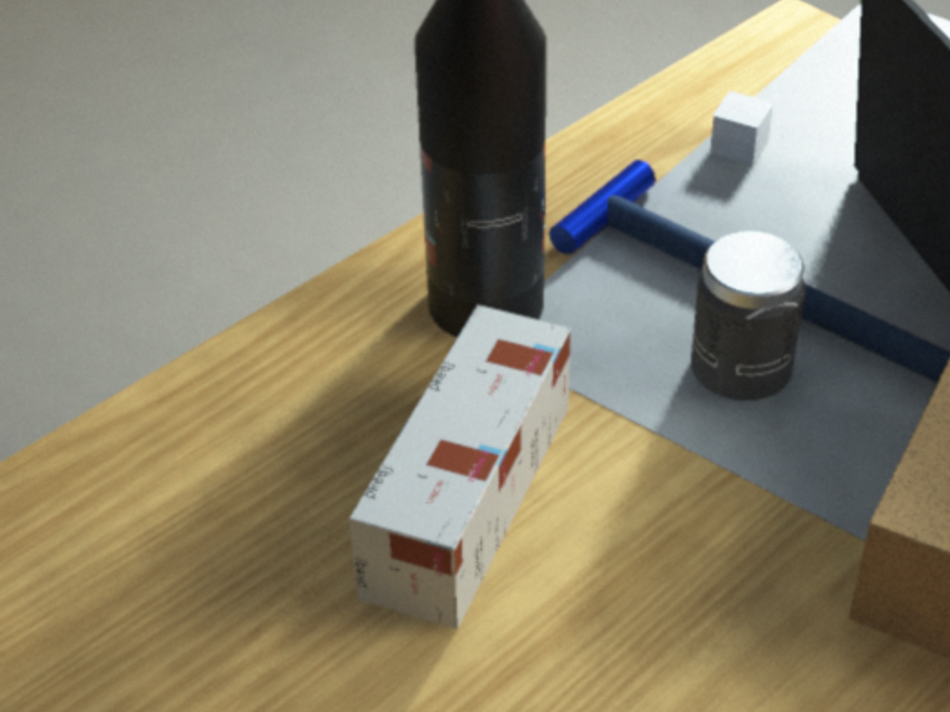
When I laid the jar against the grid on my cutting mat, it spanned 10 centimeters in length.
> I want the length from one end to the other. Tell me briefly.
10 centimeters.
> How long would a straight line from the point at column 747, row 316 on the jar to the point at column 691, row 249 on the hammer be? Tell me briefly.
13.9 centimeters
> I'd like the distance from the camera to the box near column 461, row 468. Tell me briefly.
Depth: 84.9 centimeters.
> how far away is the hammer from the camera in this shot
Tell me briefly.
The depth is 106.2 centimeters.
